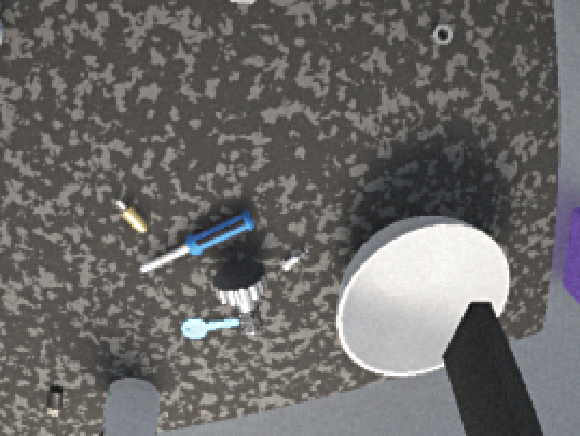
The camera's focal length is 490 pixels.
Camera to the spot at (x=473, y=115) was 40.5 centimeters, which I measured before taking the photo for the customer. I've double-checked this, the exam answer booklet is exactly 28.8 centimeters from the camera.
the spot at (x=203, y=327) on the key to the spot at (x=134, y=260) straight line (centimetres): 9.8
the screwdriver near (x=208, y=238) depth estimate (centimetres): 40.3
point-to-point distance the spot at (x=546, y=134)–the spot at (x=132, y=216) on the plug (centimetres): 38.7
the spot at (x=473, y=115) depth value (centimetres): 40.5
